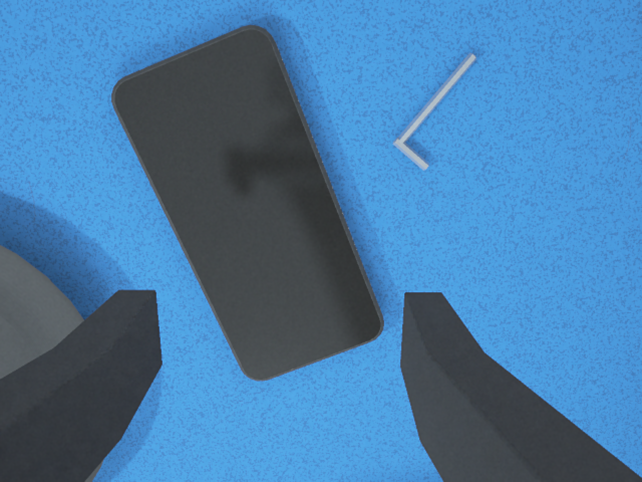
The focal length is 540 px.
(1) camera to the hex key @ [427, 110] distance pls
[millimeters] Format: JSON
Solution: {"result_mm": 240}
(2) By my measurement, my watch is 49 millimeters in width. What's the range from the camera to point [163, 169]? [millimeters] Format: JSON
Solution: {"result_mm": 239}
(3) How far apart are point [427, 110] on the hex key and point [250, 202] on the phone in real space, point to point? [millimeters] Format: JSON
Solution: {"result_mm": 89}
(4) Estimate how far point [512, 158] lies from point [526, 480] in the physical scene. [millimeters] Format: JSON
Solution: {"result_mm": 201}
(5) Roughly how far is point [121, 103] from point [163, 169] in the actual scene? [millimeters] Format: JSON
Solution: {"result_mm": 32}
